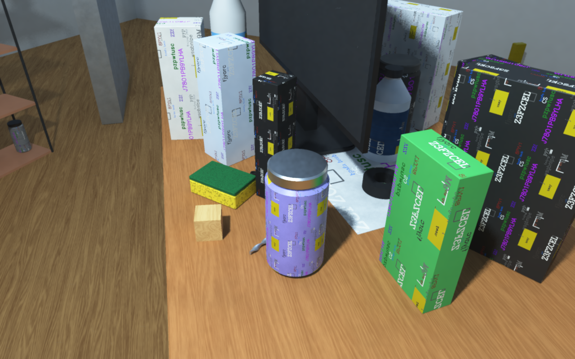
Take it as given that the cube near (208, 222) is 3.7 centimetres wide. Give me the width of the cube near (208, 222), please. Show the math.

Actual size = 3.7 cm (your figure)
Answer: 3.7 cm
